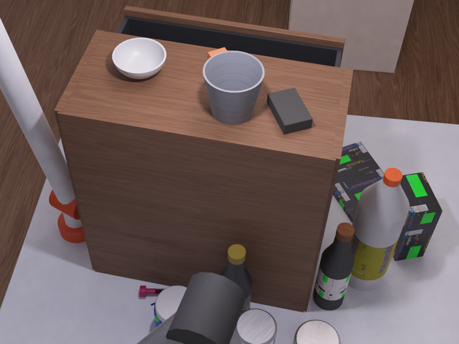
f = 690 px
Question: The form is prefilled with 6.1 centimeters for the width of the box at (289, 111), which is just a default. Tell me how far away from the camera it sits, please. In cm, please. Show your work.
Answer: Real span ≈ 4.9 cm
Edges: (275, 118), (303, 103)
Apparent span = sqrt((303 - 275)^2 + (118 - 103)^2) = 32 px
Distance from the camera = focal length * real span / apparent span = 690 * 4.9 / 32 = 105.7 cm
